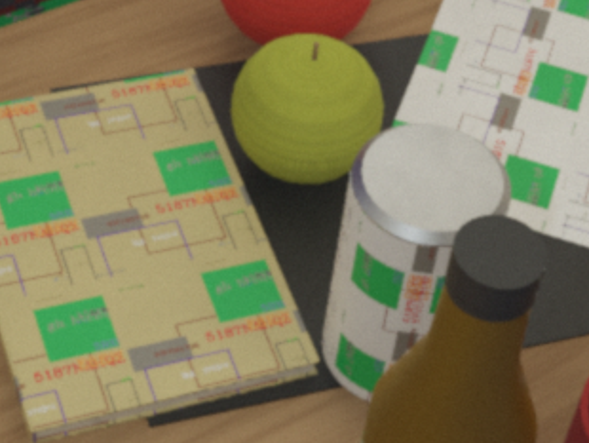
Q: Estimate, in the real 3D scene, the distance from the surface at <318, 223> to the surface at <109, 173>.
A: approx. 10 cm
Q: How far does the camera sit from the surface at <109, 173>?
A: approx. 84 cm
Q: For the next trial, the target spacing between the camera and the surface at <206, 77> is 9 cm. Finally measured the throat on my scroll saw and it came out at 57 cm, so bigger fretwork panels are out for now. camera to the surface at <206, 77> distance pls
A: approx. 91 cm
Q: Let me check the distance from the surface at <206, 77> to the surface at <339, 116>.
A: approx. 11 cm
